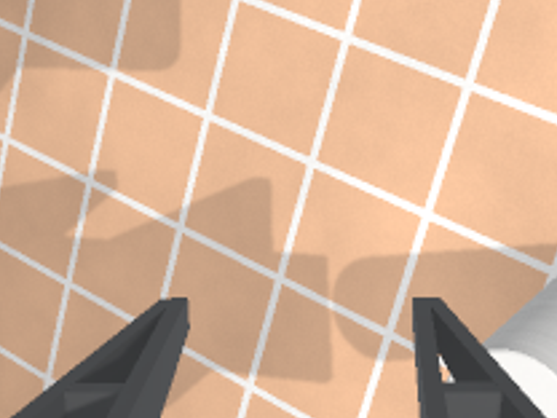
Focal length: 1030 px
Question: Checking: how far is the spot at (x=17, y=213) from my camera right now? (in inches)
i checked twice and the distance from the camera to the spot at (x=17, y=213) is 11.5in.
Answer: 11.5in

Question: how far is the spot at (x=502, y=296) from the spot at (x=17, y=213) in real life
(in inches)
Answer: 5.5in

